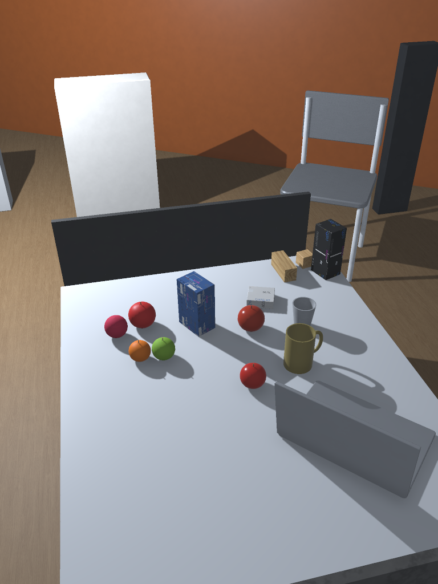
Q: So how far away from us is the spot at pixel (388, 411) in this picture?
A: 53 inches
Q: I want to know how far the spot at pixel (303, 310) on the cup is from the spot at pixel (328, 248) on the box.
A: 11.9 inches
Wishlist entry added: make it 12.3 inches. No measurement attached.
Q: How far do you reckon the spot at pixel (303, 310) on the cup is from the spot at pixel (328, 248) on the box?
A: 11.9 inches
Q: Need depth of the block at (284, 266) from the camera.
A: 71.5 inches
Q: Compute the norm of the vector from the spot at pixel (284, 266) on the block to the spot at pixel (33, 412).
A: 46 inches
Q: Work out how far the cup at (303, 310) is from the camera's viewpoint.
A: 61.6 inches
